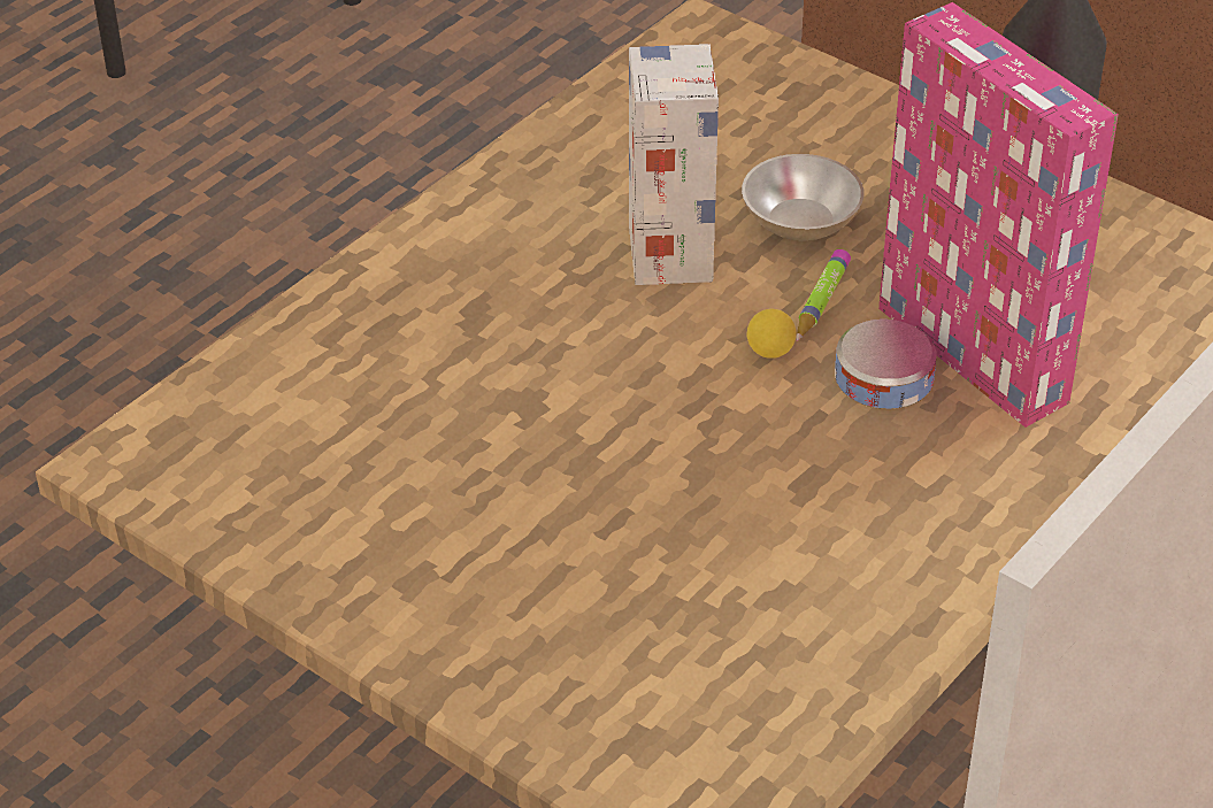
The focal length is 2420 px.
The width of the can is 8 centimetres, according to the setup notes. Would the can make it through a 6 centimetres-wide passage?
no
